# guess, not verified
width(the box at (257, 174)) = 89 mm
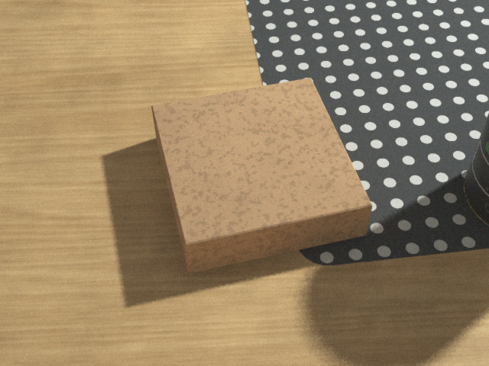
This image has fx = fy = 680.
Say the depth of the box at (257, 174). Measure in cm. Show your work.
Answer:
Real size: about 11.0 cm
Endpoints: (169, 190), (345, 151)
Apparent size = sqrt((345 - 169)^2 + (190 - 151)^2) = 180 px
Distance = focal length * real size / apparent size = 680 * 11.0 / 180 = 41.6 cm
